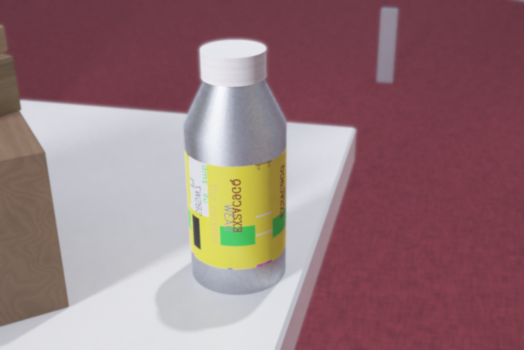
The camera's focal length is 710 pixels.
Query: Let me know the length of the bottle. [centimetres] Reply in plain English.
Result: The overall length of the bottle works out to 12.3cm.
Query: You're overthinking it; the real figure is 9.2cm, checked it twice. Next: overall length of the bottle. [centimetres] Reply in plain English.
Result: Along its longest axis, the bottle measures 9.2cm.
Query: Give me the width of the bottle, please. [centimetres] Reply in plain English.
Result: The span of the bottle from edge to edge is 3.6cm.
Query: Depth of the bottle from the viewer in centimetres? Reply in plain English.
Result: The bottle is at a depth of 23.9cm.
